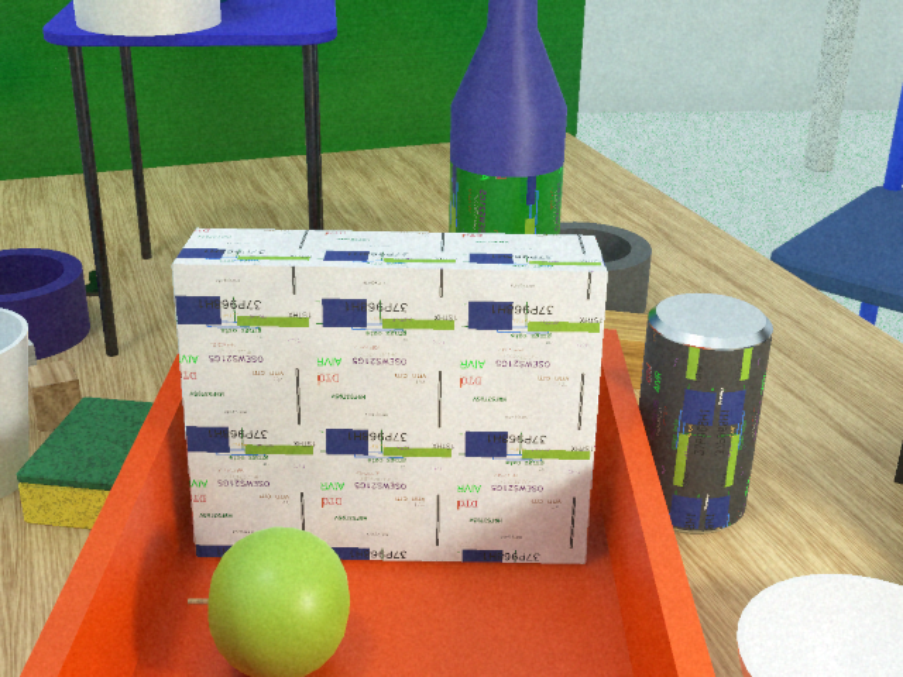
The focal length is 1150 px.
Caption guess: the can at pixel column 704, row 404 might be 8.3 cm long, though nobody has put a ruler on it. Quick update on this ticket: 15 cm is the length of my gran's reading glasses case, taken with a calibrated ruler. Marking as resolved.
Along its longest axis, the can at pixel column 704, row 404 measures 13.3 cm.
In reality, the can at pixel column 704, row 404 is 6.4 cm wide.
